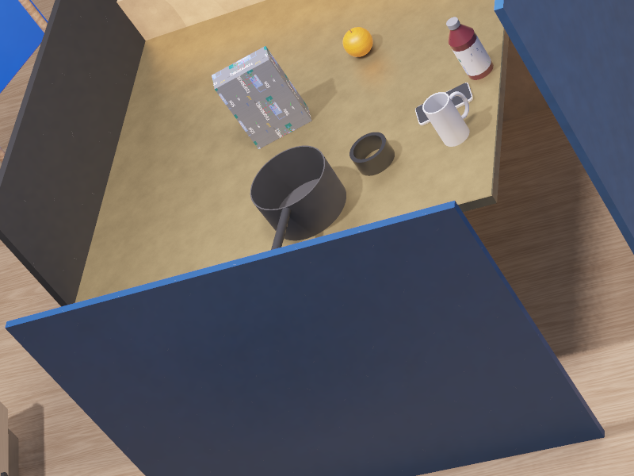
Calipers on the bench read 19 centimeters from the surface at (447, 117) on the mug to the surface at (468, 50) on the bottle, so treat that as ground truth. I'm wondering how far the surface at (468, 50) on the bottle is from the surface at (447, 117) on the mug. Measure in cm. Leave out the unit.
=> 19
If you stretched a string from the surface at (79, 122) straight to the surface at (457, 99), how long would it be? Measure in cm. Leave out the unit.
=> 96
